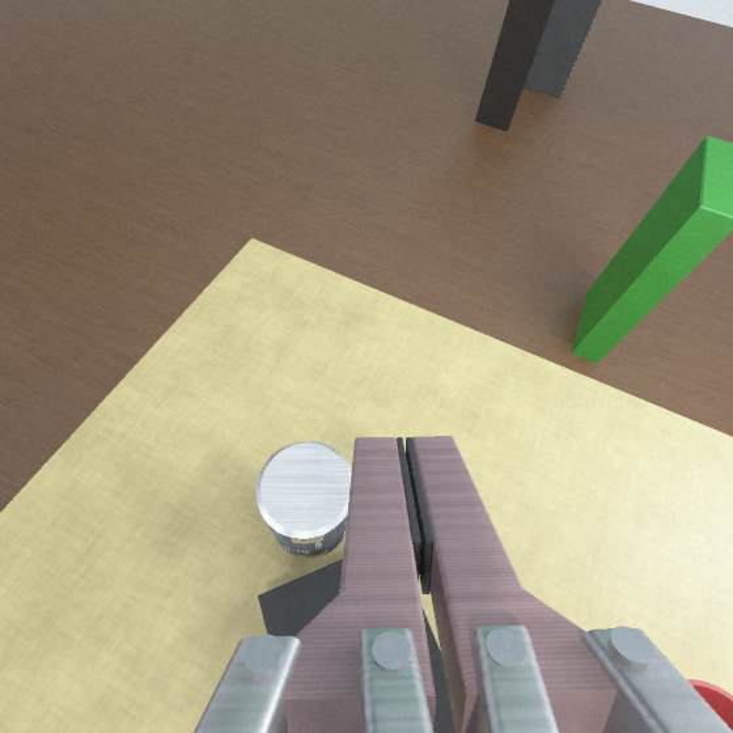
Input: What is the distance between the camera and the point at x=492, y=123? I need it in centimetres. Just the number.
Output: 219.7
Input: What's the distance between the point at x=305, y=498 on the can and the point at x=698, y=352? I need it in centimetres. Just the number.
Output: 175.3
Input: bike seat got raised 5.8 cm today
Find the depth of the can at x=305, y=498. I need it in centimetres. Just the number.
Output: 31.9
